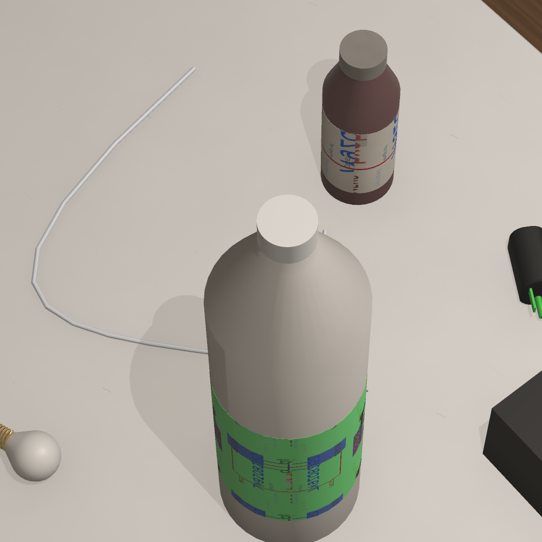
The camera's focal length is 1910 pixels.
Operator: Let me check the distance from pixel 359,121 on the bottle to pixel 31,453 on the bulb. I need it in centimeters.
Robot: Measured in 3D, the distance from pixel 359,121 on the bottle to pixel 31,453 on the bulb is 29.3cm.
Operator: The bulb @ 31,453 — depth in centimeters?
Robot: Measured from the camera, the bulb @ 31,453 is 117.3cm away.
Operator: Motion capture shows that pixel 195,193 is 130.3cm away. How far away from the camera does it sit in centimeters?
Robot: The camera sees pixel 195,193 at a depth of 130.3cm.
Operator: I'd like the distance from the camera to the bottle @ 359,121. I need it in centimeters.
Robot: Seen from the camera, the bottle @ 359,121 lies at a depth of 121.1cm.
